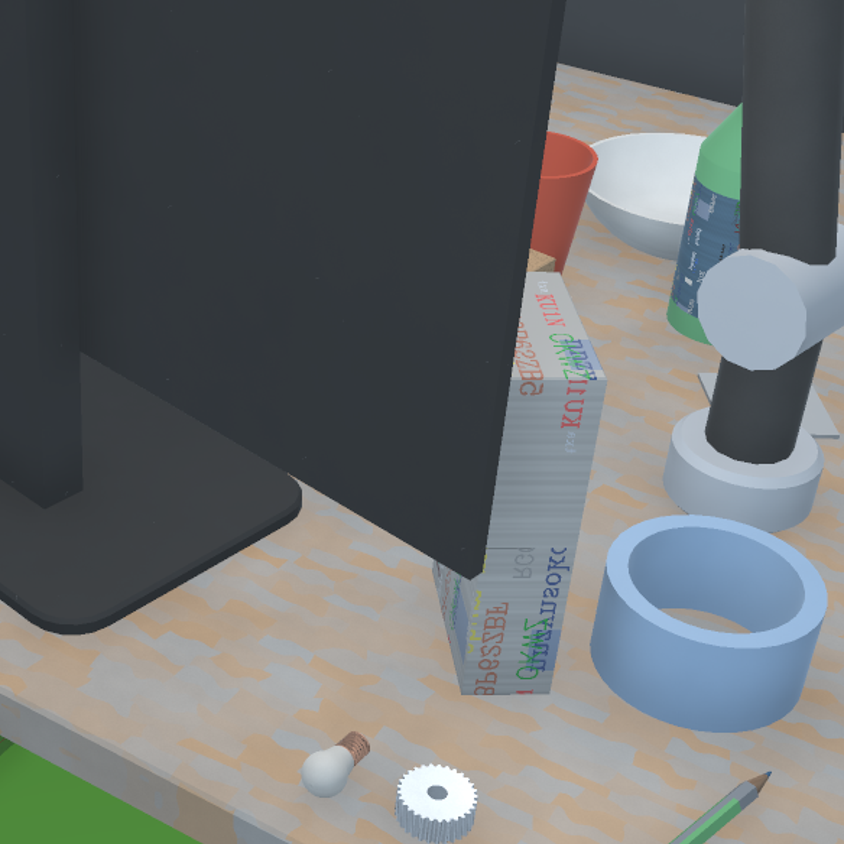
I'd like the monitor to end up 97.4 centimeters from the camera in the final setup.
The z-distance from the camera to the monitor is 72 centimeters.
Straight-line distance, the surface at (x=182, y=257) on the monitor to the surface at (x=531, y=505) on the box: 18.1 centimeters.
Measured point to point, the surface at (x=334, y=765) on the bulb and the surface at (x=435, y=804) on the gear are 4.3 centimeters apart.
